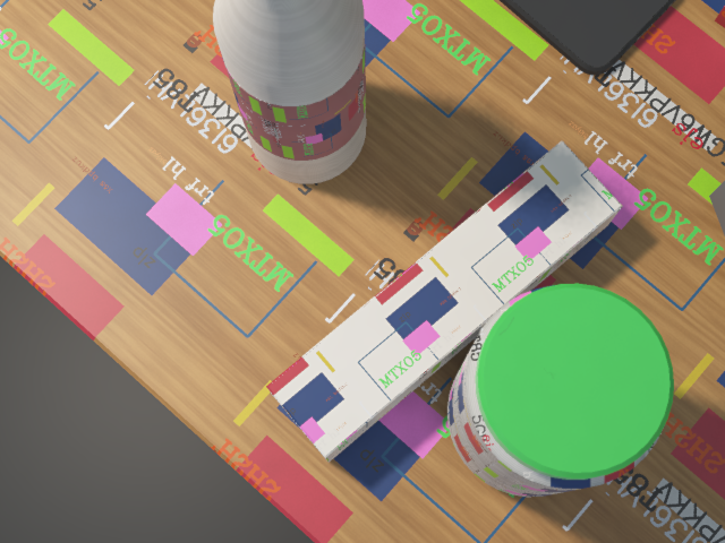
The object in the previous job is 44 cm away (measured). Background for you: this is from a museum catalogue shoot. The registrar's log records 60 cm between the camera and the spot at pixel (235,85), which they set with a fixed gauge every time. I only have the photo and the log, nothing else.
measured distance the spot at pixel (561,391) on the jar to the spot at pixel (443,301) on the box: 14 cm
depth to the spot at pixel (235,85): 60 cm
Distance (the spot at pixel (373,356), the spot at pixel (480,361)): 13 cm
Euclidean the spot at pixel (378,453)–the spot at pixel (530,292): 17 cm
